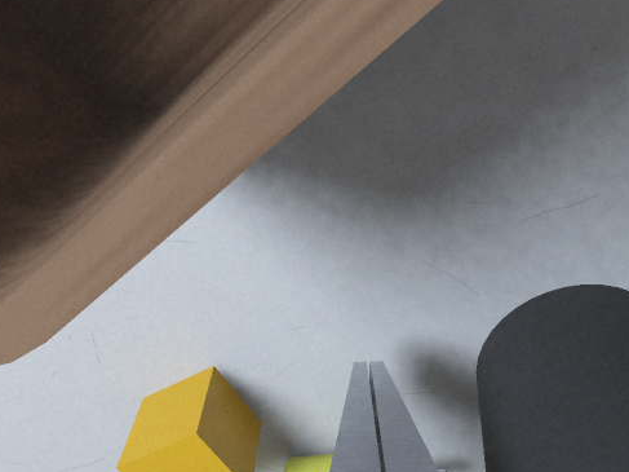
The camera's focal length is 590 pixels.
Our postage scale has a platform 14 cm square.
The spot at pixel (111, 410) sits 18.5 cm from the camera.
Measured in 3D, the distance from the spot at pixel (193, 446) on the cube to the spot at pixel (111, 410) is 4.3 cm.
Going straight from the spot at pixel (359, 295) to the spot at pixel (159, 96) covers 7.3 cm.
